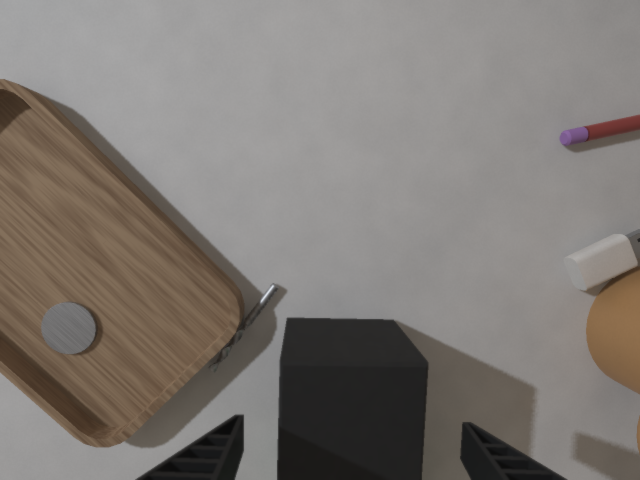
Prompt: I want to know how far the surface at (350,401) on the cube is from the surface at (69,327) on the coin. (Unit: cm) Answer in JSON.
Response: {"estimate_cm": 13.7}

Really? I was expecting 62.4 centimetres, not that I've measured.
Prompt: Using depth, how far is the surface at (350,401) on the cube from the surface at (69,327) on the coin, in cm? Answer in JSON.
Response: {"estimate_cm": 13.7}

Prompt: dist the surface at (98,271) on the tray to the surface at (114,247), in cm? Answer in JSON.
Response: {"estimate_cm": 1.4}

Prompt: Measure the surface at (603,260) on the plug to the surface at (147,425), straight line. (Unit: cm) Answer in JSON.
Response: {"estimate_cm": 24}

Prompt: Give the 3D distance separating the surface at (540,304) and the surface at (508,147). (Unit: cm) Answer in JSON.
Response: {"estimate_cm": 8.2}

